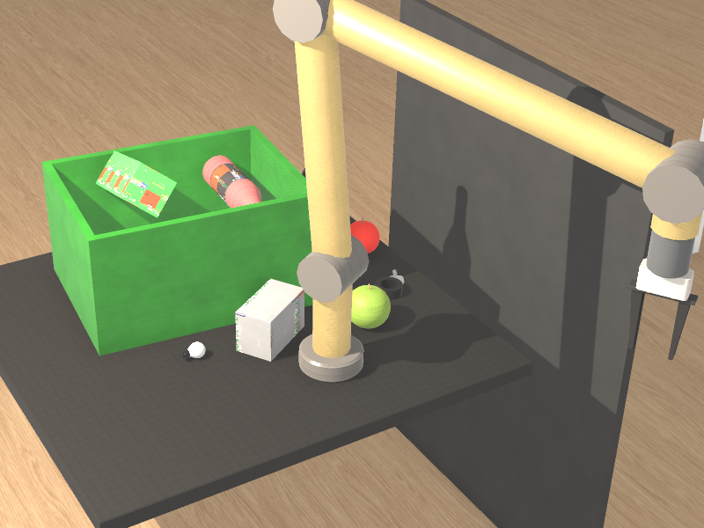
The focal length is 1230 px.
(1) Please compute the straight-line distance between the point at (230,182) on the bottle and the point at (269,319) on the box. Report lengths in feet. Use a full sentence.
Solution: The Euclidean distance from the point at (230,182) on the bottle to the point at (269,319) on the box measures 1 ft.
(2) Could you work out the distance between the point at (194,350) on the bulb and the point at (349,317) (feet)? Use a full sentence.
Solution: A string stretched from the point at (194,350) on the bulb to the point at (349,317) would measure 0.9 ft.
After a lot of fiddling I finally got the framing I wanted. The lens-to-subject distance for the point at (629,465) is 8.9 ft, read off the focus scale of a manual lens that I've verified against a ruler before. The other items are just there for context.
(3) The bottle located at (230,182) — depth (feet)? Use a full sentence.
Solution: Measured from the camera, the bottle located at (230,182) is 6.7 ft away.
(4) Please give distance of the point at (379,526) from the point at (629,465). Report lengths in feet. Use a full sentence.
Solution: The vector from the point at (379,526) to the point at (629,465) has a length of 1.9 ft.
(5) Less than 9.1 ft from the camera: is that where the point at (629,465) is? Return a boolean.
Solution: true
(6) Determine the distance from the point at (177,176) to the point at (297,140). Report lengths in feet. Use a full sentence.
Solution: Going straight from the point at (177,176) to the point at (297,140) covers 6.5 ft.
